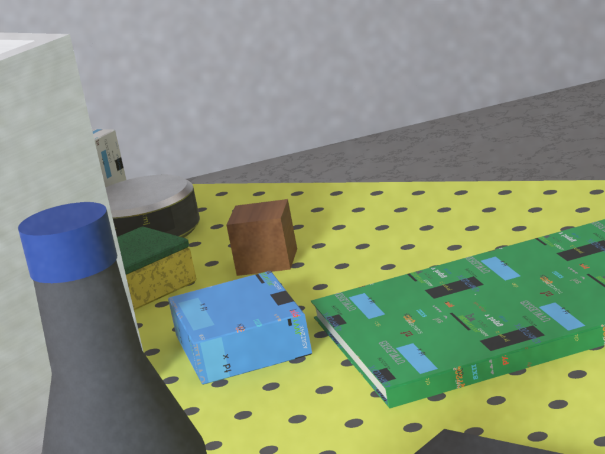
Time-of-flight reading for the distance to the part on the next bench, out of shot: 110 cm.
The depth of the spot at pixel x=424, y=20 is 425.4 cm.
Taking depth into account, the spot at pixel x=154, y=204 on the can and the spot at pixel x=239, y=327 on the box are 25.3 cm apart.
